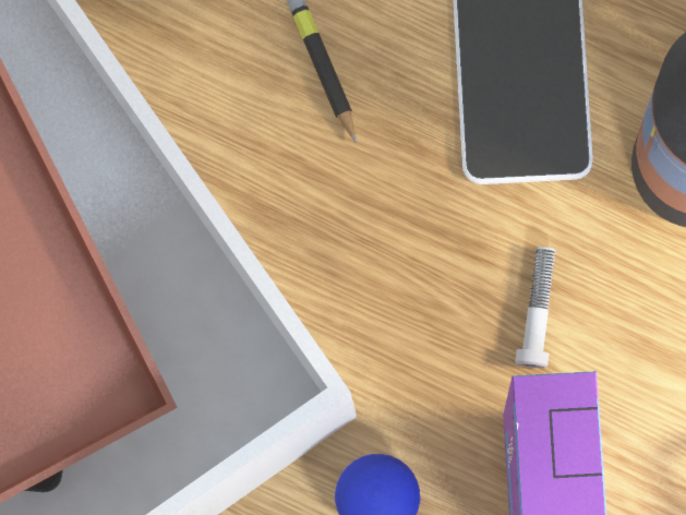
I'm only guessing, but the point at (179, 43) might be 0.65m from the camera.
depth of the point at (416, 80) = 1.52m.
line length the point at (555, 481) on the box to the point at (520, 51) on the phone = 0.31m.
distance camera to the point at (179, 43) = 1.53m.
